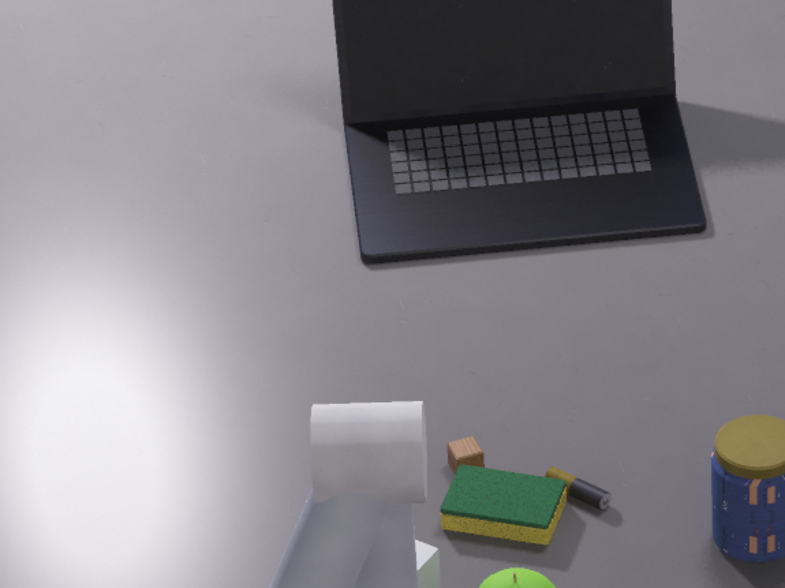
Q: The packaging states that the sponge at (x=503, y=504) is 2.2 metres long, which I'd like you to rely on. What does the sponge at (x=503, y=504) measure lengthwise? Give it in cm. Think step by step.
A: 2.2 metres can't be right, so I'll go by the picture.
Depth: about 367.1 cm
Endpoints: (446, 495), (561, 513)
Size in the image = sqrt((561 - 446)^2 + (513 - 495)^2) = 116 px
Focal length: about 3980 px
Actual size = depth * size in the image / focal length = 367.1 * 116 / 3980 = 10.7 cm
